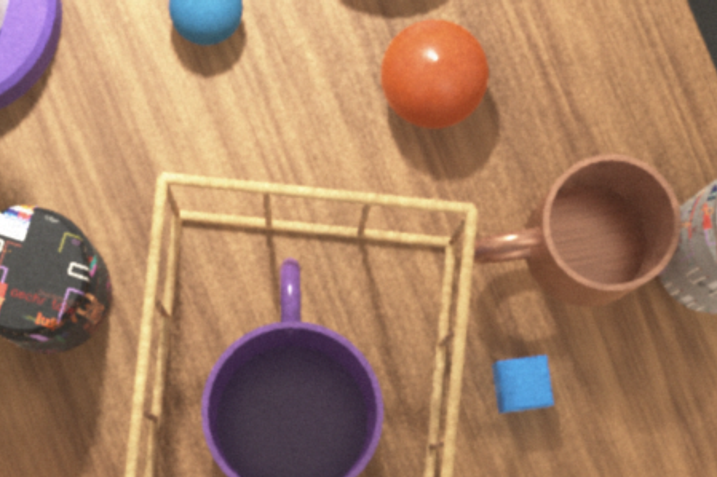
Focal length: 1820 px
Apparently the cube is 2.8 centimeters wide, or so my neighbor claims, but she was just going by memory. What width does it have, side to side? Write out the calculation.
Distance from the camera ≈ 95.1 cm
Edge pixels: (496, 387), (550, 380)
Apparent size = √((550 − 496)² + (387 − 380)²) = 54 px
True size = distance from the camera × apparent size ÷ focal length = 95.1 × 54 ÷ 1820 = 2.8 cm
